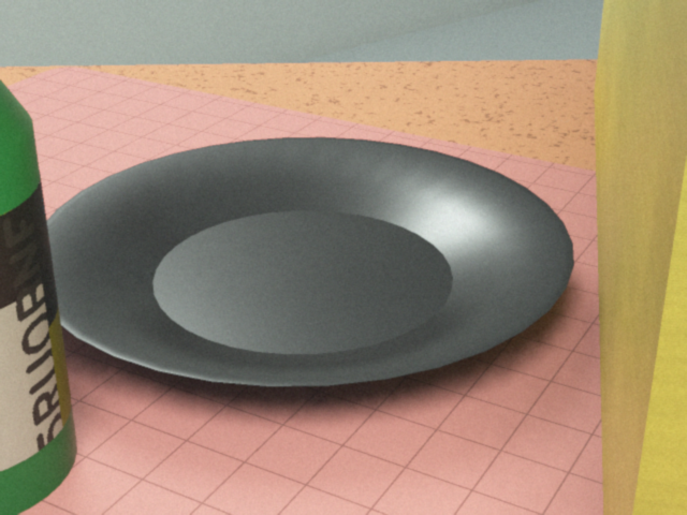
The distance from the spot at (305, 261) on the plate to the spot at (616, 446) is 16 cm.
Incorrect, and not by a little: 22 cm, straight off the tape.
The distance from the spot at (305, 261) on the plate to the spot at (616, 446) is 22 cm.
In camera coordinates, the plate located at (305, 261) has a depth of 54.5 cm.
